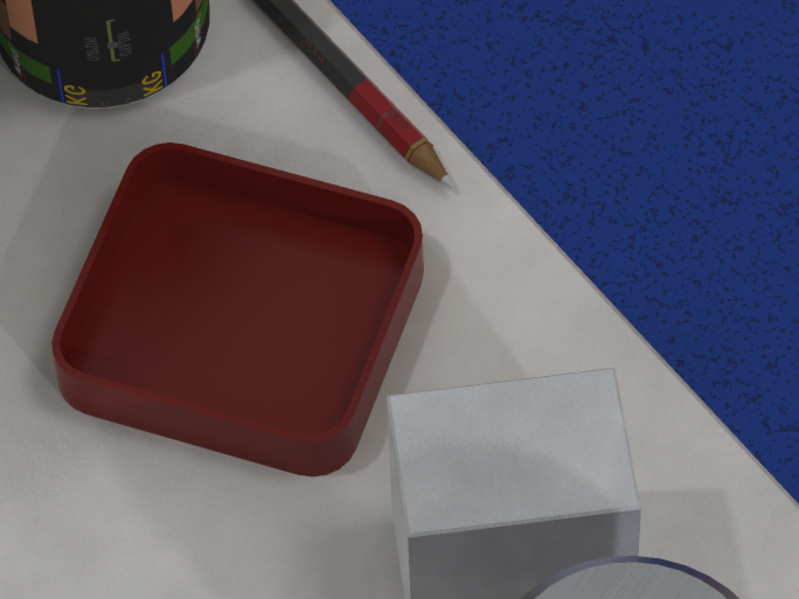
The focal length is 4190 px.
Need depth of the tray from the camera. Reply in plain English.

1.225 meters from the camera.

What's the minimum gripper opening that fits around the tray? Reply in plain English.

roughly 0.093 meters

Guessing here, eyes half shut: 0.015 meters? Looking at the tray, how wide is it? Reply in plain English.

0.093 meters, roughly.

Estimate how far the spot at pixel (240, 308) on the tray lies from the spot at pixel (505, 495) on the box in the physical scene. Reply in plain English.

roughly 0.142 meters

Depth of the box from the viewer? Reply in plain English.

Close to 1.113 meters.

